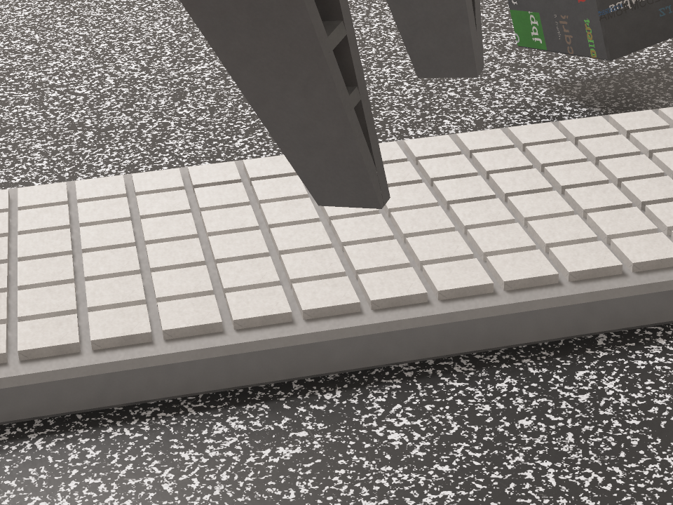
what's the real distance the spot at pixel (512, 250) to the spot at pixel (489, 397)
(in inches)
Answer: Around 2.2 inches, point to point.
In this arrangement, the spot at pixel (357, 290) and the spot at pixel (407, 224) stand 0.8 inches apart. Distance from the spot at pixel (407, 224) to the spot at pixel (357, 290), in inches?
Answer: 0.8 inches
